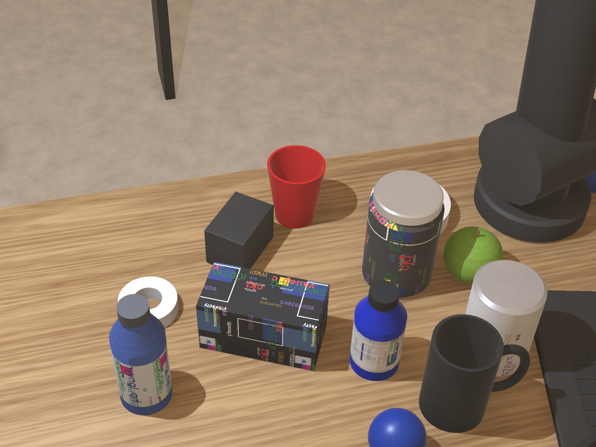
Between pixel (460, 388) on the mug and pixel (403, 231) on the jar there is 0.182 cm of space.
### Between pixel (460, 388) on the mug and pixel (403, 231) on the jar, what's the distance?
It looks closer to 0.182 meters, so I'd double-check that 0.182 cm.

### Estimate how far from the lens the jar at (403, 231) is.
about 0.968 meters

